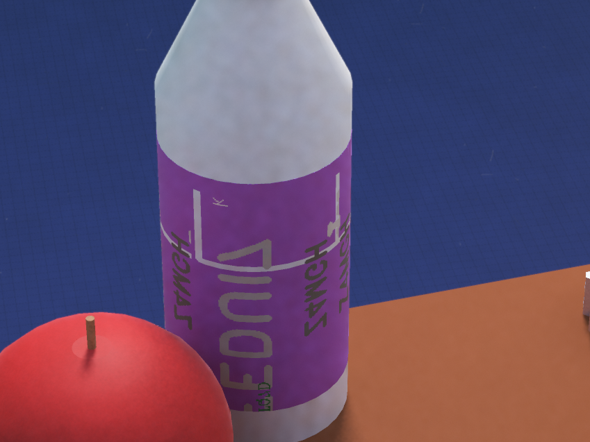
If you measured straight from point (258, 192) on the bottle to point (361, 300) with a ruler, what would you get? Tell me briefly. It's about 139 cm.
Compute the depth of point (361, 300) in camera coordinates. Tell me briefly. It's 203.5 cm away.
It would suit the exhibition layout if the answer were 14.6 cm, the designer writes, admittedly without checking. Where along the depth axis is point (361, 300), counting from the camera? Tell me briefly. 203.5 cm, roughly.
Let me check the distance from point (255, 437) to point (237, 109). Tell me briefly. Estimated: 11.9 cm.
